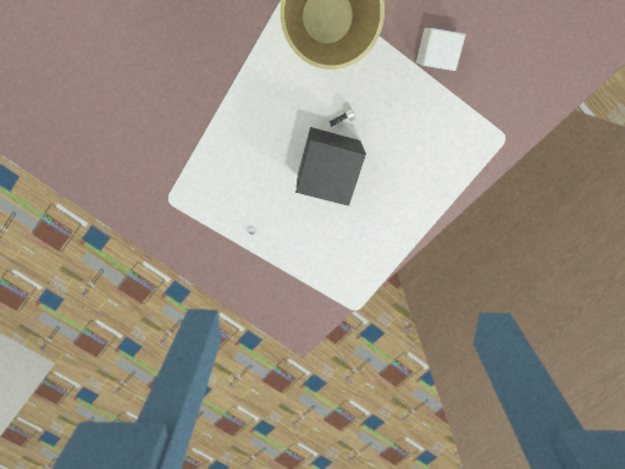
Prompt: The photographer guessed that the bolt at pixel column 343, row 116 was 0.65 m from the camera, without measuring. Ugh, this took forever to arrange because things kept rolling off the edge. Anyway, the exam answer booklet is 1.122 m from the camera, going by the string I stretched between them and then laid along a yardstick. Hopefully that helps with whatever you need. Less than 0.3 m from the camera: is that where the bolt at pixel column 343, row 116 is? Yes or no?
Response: no

